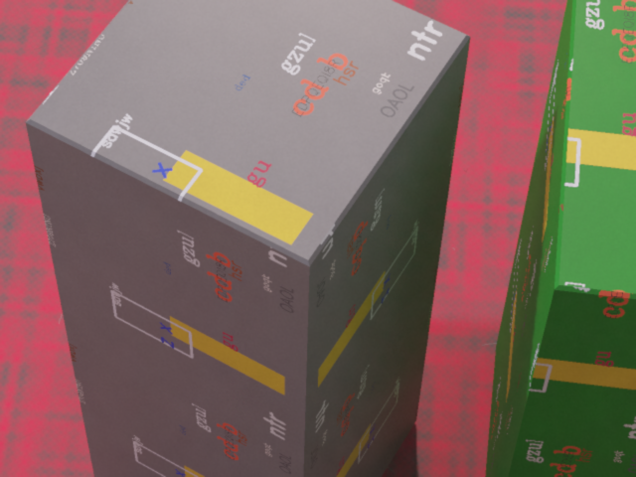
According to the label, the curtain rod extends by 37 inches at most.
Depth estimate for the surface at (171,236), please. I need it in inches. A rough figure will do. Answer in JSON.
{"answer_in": 16}
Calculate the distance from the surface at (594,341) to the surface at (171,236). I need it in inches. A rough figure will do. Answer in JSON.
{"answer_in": 4}
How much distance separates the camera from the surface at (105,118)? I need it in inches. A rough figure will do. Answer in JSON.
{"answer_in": 15}
